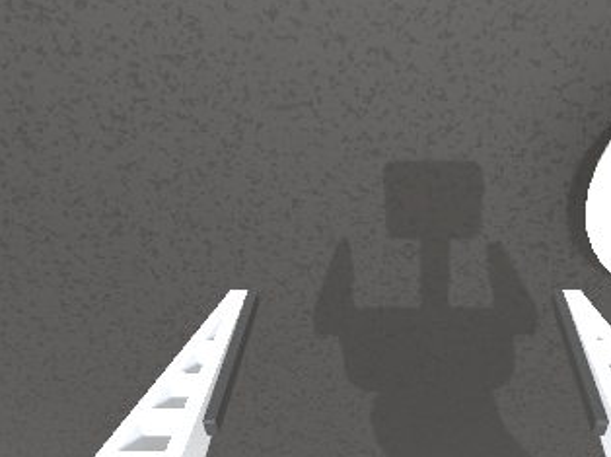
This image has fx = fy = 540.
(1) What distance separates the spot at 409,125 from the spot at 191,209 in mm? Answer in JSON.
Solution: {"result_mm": 120}
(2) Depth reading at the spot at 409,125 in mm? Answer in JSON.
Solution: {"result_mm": 243}
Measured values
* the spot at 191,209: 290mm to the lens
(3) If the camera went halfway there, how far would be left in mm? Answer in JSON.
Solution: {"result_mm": 145}
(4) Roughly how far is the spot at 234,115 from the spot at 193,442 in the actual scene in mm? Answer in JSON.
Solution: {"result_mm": 176}
